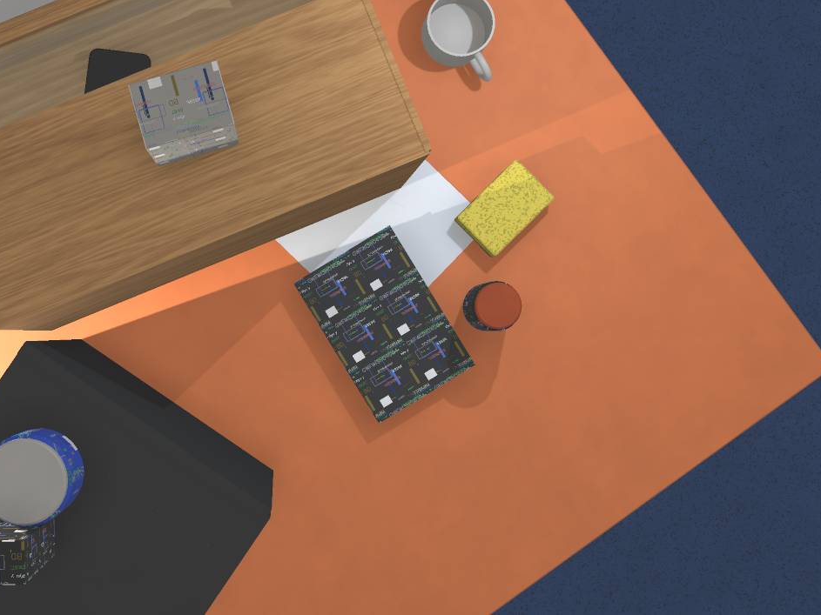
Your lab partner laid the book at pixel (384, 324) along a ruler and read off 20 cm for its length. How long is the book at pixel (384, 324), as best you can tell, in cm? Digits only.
20
